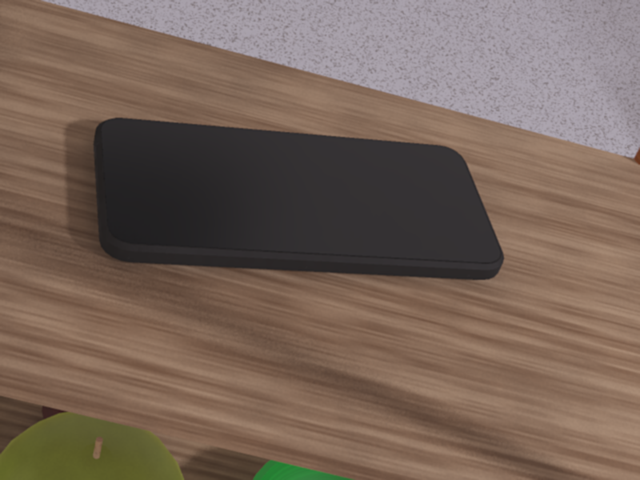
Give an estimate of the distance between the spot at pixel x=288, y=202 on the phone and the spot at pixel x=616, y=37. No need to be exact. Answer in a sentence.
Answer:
Measured point to point, the spot at pixel x=288, y=202 on the phone and the spot at pixel x=616, y=37 are 204 cm apart.
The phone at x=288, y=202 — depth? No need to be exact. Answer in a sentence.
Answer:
The depth of the phone at x=288, y=202 is 41 cm.
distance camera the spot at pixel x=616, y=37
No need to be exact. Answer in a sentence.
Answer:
The camera sees the spot at pixel x=616, y=37 at a depth of 232 cm.
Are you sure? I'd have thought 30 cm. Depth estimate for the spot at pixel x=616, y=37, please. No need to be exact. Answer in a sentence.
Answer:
The distance between the lens and the spot at pixel x=616, y=37 is 232 cm.
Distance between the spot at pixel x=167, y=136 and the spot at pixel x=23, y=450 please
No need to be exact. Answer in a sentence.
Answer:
Taking depth into account, the spot at pixel x=167, y=136 and the spot at pixel x=23, y=450 are 13 cm apart.
